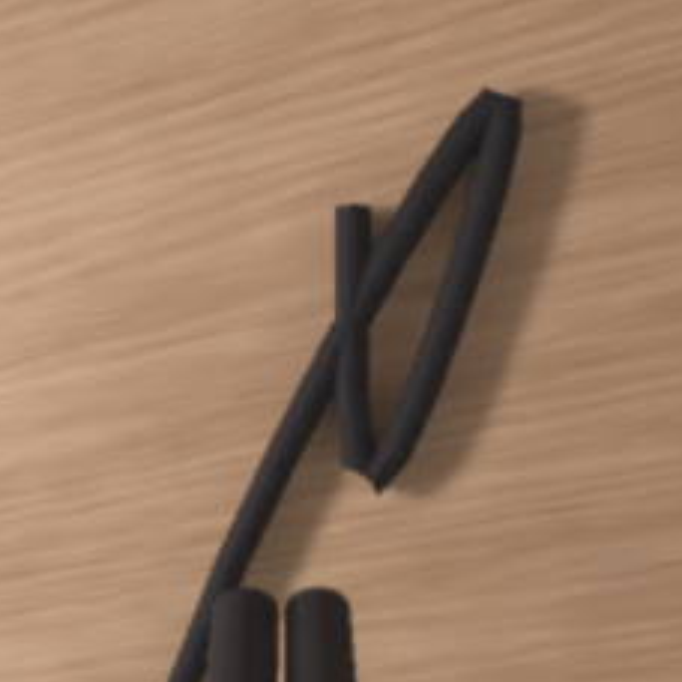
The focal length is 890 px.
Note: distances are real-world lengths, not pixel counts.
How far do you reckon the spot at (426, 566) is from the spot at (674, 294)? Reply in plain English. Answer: My estimate is 6.7 cm.
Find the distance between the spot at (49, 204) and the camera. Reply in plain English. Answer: It's 18.3 cm away.
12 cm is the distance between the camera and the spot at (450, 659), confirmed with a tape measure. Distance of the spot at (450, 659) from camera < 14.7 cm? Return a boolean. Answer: true
